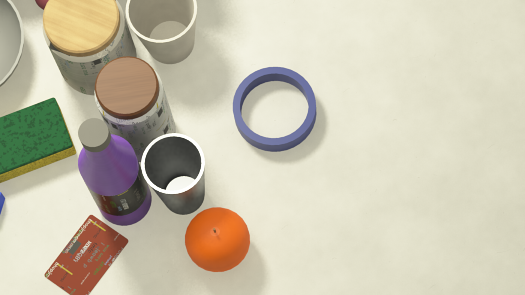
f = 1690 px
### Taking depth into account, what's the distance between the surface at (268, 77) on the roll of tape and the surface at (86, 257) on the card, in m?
Around 0.28 metres.

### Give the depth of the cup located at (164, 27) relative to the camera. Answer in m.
Around 1.92 metres.

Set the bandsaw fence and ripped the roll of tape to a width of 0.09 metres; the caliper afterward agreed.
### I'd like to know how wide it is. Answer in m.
0.09 metres.

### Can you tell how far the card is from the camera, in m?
Around 1.81 metres.

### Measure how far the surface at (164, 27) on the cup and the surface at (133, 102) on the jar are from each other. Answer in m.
Around 0.21 metres.

